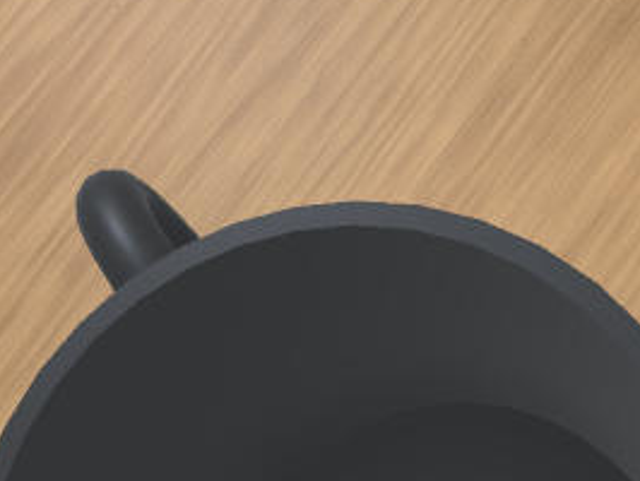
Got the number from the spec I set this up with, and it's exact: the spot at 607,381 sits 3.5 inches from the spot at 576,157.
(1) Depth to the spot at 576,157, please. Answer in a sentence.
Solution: The camera is separated from the spot at 576,157 by 8.3 inches.
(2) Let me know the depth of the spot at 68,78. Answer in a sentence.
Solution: In camera coordinates, the spot at 68,78 has a depth of 10 inches.
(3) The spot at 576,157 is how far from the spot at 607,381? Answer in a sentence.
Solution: The vector from the spot at 607,381 to the spot at 576,157 has a length of 3.5 inches.
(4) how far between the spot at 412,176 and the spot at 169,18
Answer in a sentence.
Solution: Taking depth into account, the spot at 412,176 and the spot at 169,18 are 2.8 inches apart.
